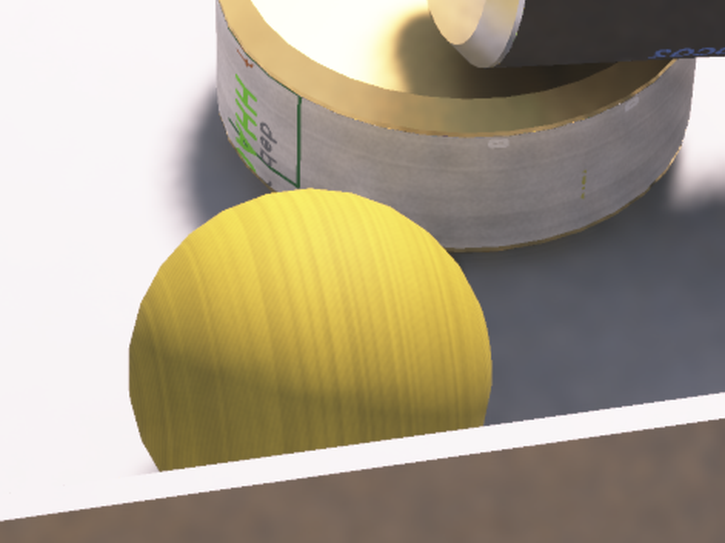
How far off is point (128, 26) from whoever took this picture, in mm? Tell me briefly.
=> That's 685 mm.
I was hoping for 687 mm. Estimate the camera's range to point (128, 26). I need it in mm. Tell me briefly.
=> Roughly 685 mm.
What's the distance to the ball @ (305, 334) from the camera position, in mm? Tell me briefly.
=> Roughly 552 mm.
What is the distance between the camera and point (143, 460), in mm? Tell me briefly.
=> Roughly 604 mm.
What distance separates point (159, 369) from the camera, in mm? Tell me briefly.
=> Approximately 563 mm.
